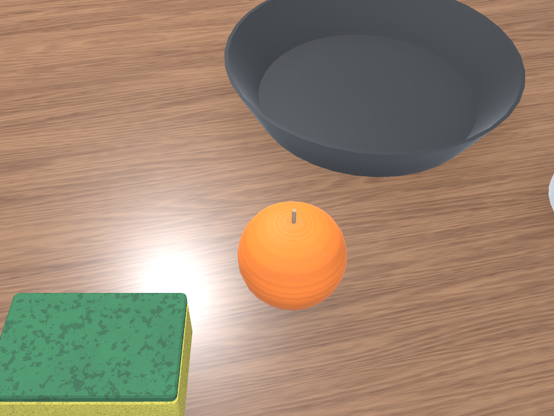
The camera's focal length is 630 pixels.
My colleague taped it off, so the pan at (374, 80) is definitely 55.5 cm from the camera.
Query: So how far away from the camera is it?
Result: 55.5 cm.
